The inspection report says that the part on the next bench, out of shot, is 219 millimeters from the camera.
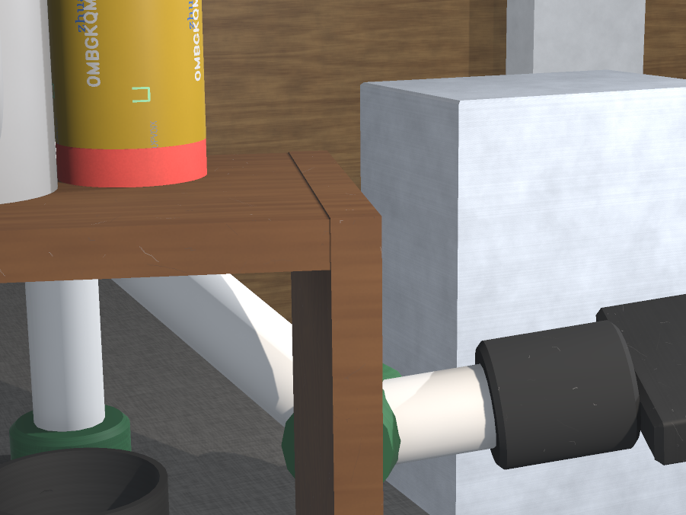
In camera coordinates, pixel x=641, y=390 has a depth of 666 millimeters.
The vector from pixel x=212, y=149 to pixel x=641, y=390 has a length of 3079 millimeters.
